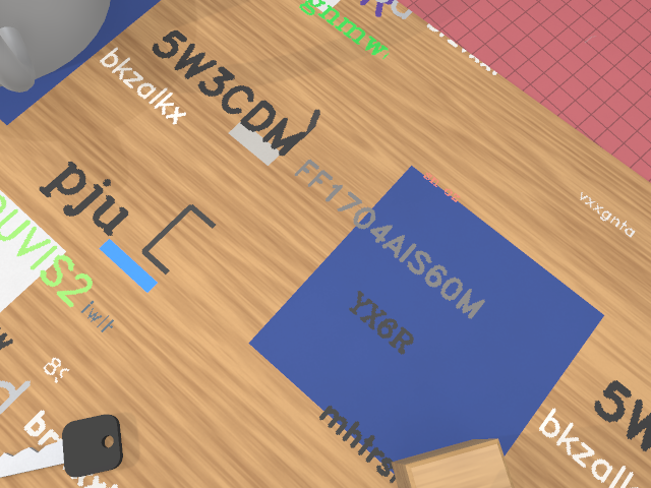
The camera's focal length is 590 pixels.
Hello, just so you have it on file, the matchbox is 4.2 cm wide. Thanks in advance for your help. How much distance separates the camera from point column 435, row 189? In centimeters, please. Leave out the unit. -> 23.6
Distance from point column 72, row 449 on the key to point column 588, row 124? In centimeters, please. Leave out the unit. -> 23.5
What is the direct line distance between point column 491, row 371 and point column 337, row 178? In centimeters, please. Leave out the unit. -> 9.4
